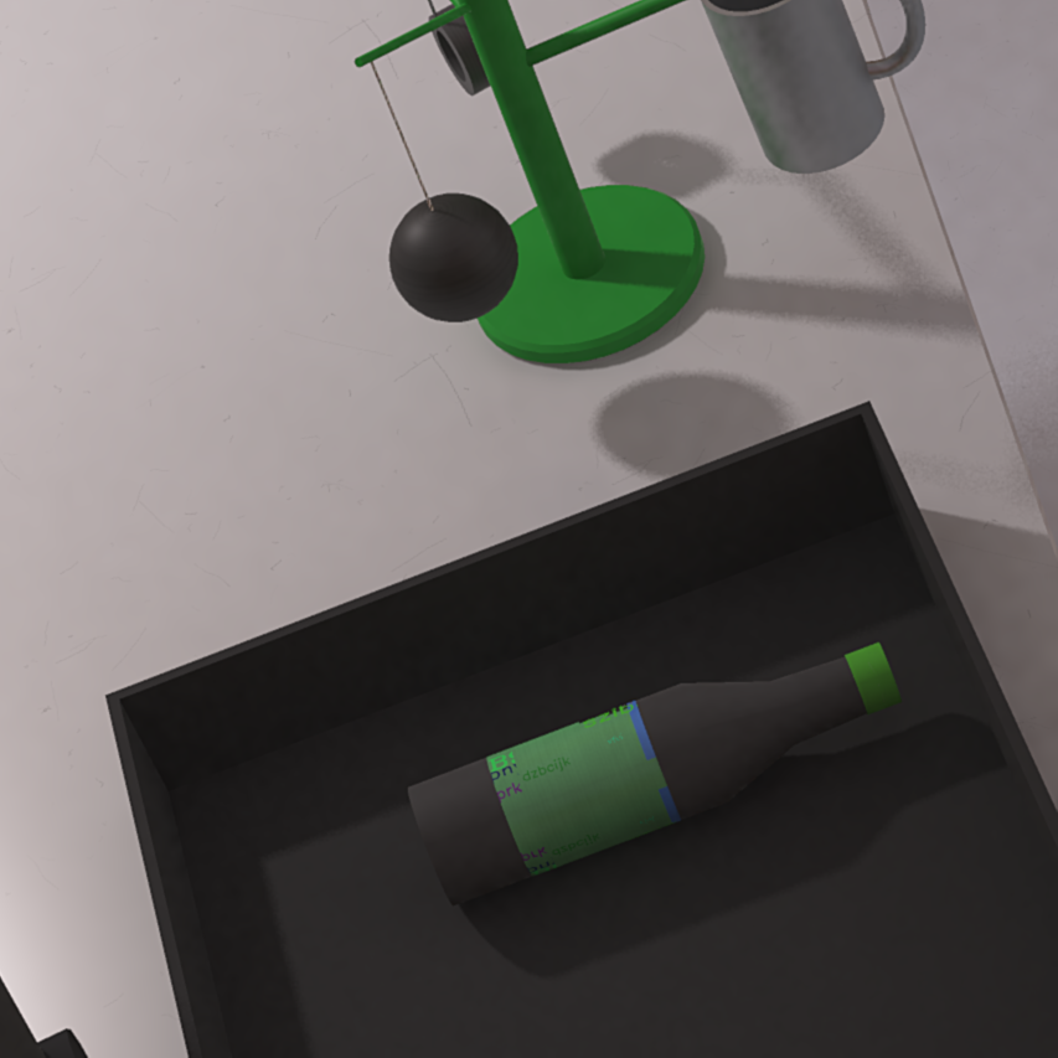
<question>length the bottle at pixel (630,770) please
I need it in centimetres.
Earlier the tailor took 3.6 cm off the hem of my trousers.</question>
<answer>23</answer>
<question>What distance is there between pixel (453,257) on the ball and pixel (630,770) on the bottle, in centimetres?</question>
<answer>32</answer>
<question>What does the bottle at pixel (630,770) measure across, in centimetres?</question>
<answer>6</answer>
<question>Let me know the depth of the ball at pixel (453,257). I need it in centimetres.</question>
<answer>219</answer>
